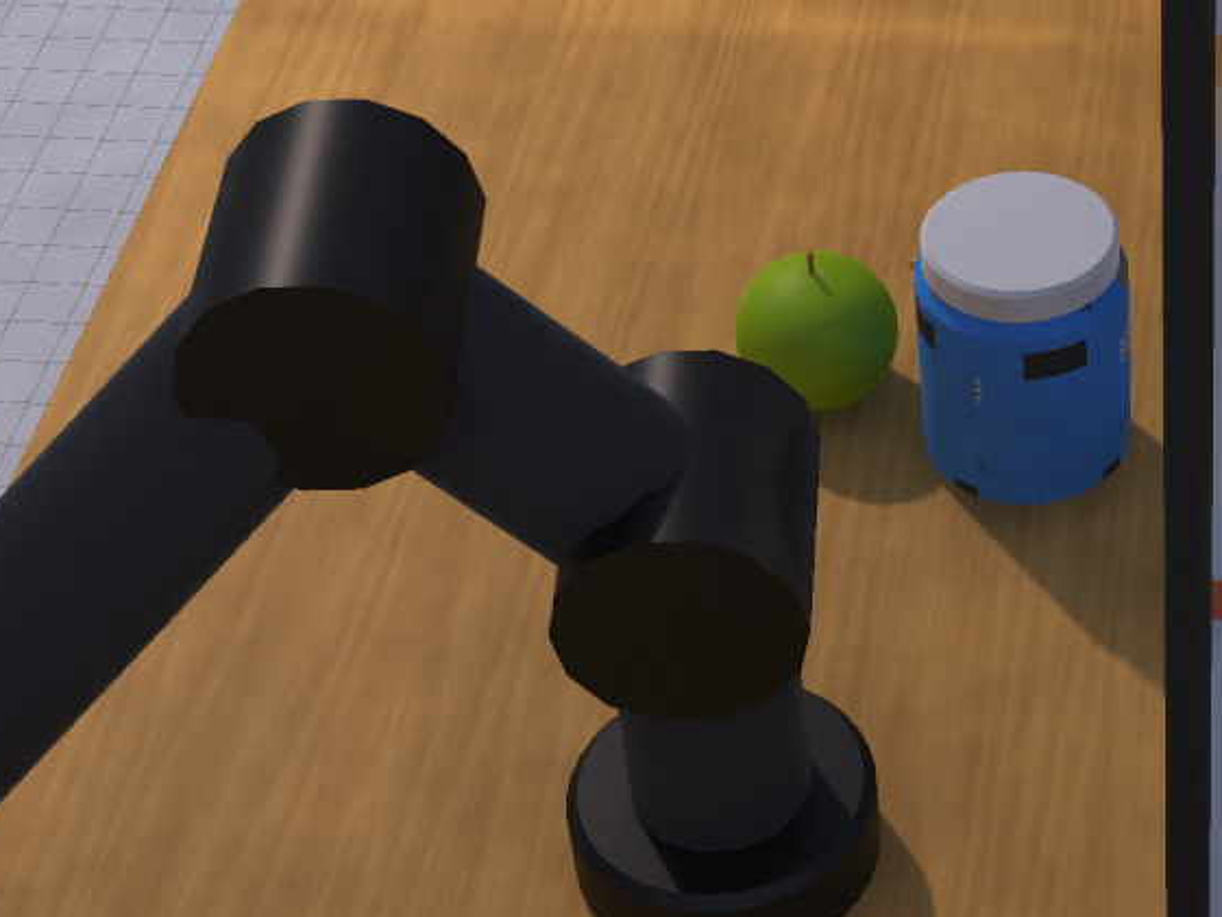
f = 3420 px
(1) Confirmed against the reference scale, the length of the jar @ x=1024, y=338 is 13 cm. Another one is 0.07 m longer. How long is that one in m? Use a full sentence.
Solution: It works out to 0.2 m.
